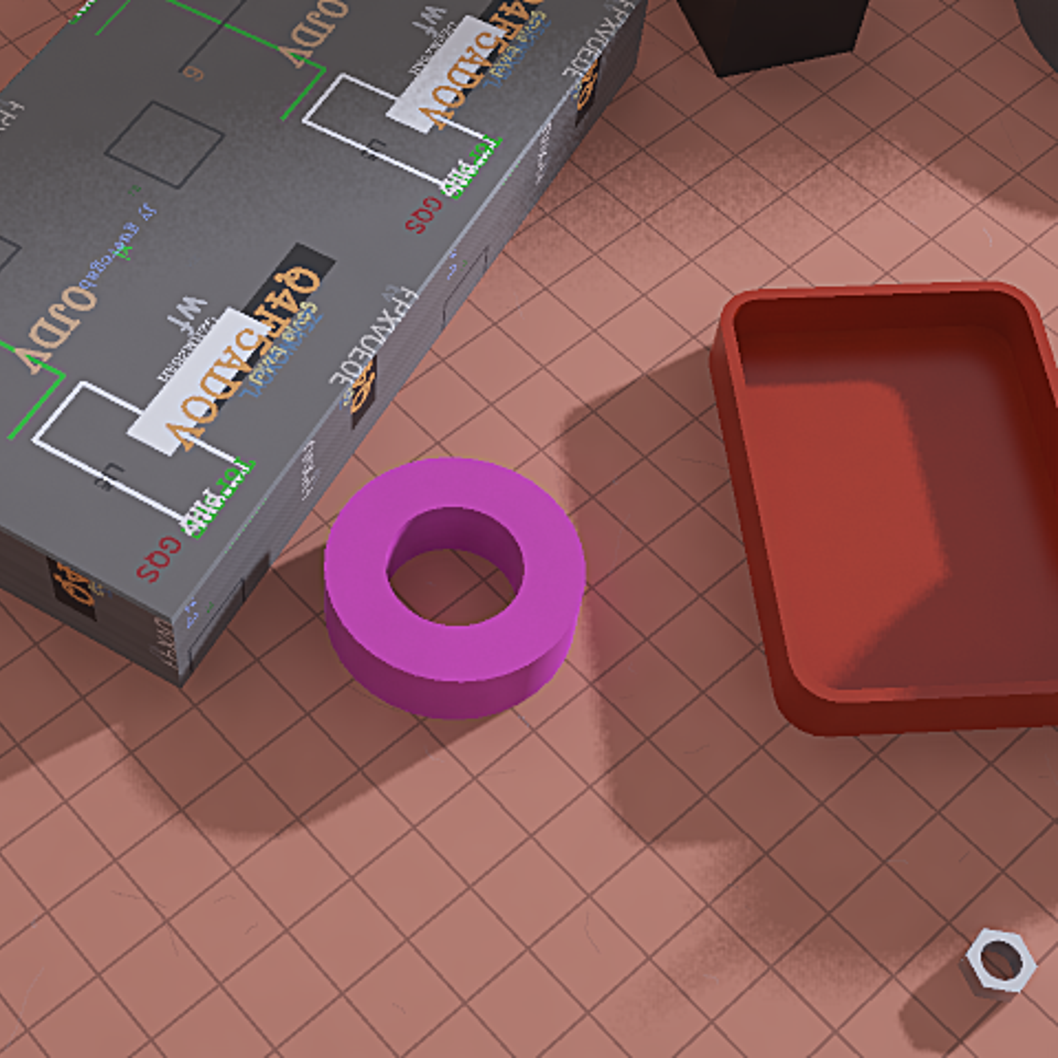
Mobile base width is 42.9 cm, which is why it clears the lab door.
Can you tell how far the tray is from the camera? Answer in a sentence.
Measured from the camera, the tray is 47 cm away.
